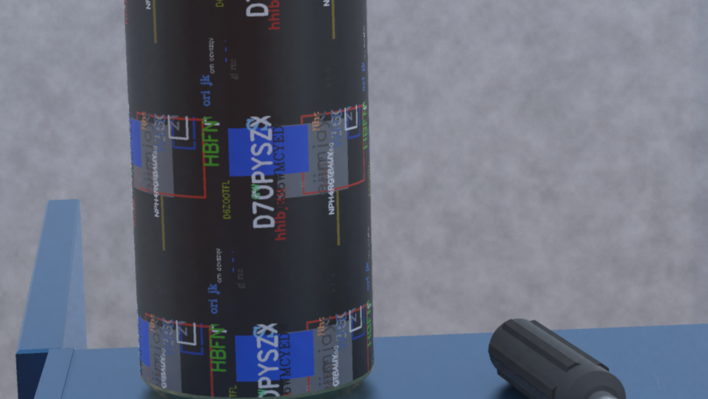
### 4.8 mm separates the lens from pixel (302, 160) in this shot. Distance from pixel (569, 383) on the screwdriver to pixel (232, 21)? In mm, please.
They're about 126 mm apart.

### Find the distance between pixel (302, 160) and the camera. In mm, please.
Roughly 508 mm. The 4.8 mm figure must have the wrong number or unit.

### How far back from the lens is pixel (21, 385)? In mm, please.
Around 590 mm.

